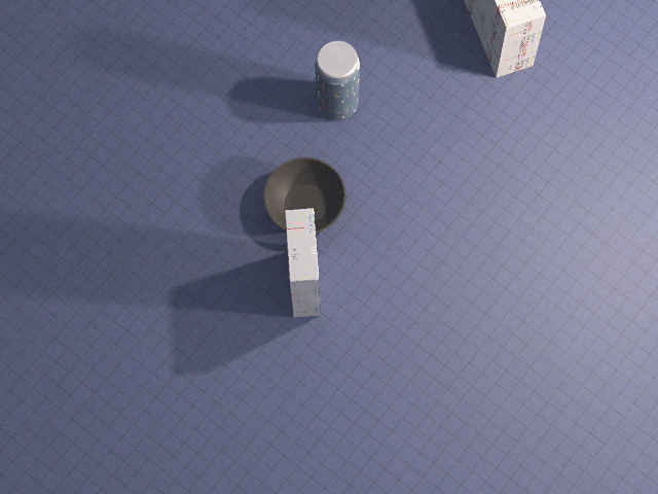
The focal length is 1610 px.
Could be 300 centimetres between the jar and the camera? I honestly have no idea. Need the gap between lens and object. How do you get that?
Real size: about 5.9 cm
Edges: (316, 80), (358, 80)
Size in pixels = 358 - 316 = 42 px
Distance = focal length * real size / size in pixels = 1610 * 5.9 / 42 = 226.2 cm
